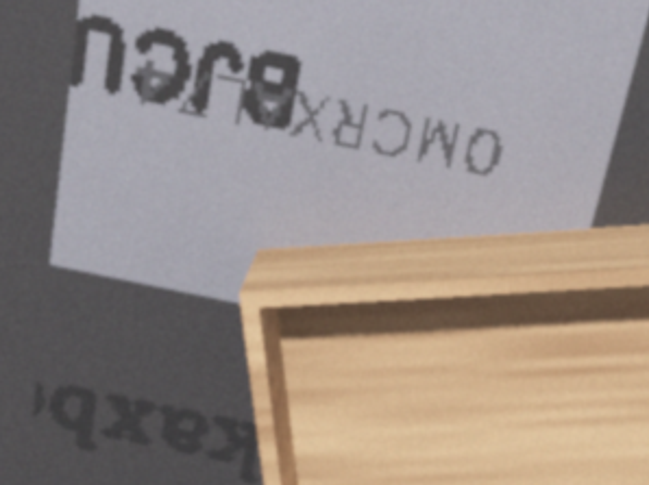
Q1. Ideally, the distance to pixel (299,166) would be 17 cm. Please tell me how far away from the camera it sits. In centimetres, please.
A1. 17.9 cm

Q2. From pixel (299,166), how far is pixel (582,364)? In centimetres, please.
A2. 4.7 cm

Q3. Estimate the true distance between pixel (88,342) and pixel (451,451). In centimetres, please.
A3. 5.4 cm

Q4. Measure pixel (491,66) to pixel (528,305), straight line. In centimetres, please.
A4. 3.2 cm

